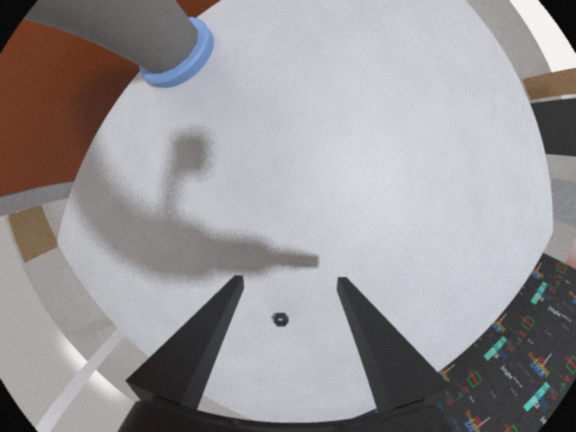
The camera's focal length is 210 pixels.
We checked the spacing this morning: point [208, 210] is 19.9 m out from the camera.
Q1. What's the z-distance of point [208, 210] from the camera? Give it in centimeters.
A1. About 19.9 centimetres, going by the photo. Is 19.9 m a typo?

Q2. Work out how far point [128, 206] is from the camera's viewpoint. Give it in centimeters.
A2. 19.9 centimetres.

